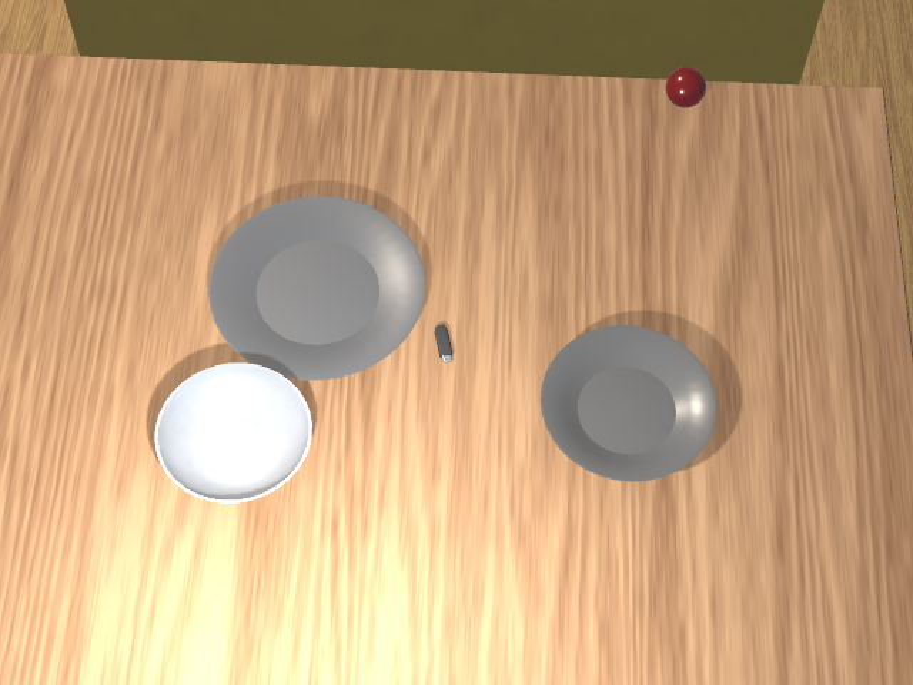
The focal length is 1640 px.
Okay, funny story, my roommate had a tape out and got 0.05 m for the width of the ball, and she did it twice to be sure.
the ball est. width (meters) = 0.05
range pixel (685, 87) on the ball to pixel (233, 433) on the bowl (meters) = 0.72
